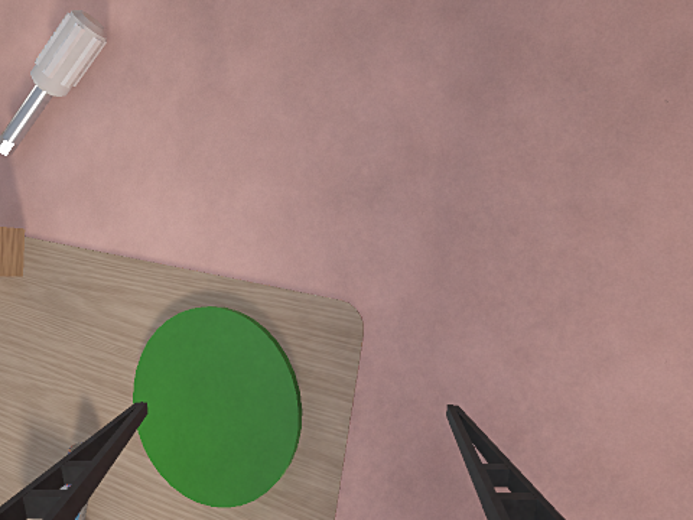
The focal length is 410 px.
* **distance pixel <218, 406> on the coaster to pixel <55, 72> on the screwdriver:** 20 cm
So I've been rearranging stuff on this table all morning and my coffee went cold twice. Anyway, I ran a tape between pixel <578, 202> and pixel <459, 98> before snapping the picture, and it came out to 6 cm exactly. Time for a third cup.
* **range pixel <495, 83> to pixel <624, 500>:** 16 cm
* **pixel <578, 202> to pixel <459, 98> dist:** 6 cm
